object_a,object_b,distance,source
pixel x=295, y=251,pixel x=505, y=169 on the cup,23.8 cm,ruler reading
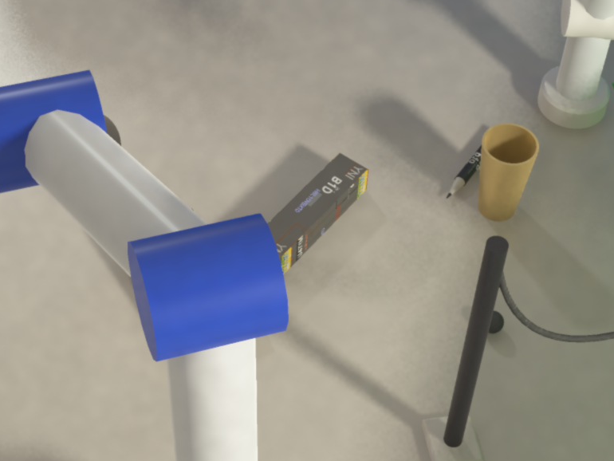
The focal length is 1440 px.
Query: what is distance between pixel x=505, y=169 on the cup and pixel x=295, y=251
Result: 23.8 cm.
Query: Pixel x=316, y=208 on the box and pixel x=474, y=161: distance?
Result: Approx. 20.3 cm.
